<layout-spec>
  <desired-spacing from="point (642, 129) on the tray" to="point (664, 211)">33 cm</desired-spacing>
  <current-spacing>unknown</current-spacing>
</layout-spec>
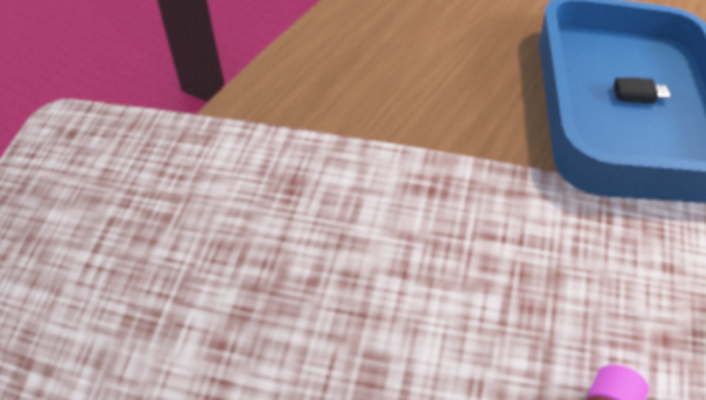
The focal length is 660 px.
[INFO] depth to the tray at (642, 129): 27.4 cm
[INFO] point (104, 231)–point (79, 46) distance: 186.8 cm
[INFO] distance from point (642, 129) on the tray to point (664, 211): 4.5 cm
